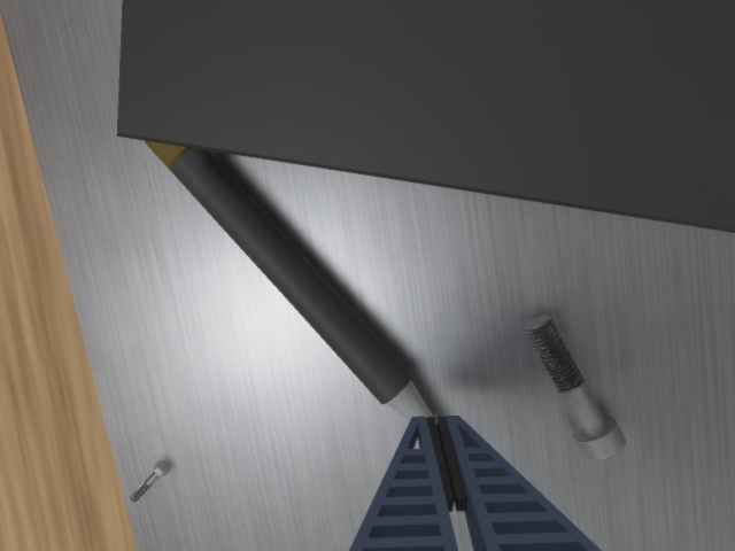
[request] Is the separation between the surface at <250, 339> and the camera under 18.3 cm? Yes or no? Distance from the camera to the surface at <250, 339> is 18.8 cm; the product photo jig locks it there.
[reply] no
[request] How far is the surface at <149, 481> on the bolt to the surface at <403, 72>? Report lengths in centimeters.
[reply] about 16.9 cm
